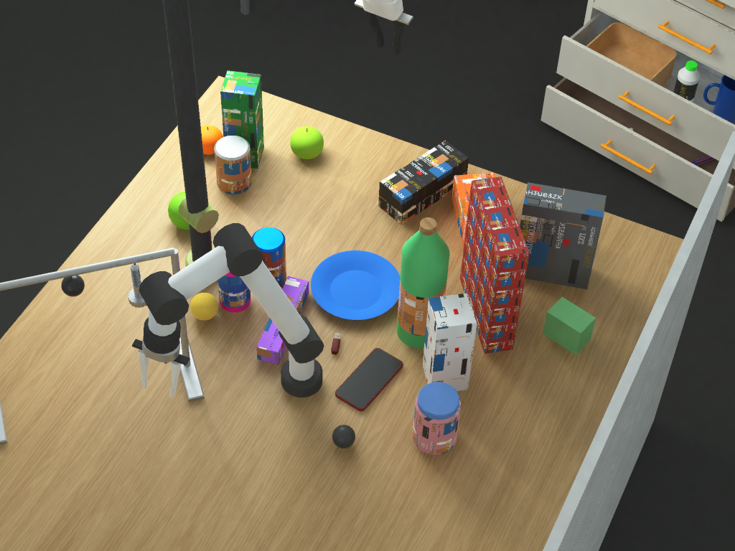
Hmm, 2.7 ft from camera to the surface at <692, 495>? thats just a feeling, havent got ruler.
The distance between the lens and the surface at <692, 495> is 11 ft.
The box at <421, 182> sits 9.8 ft from the camera.
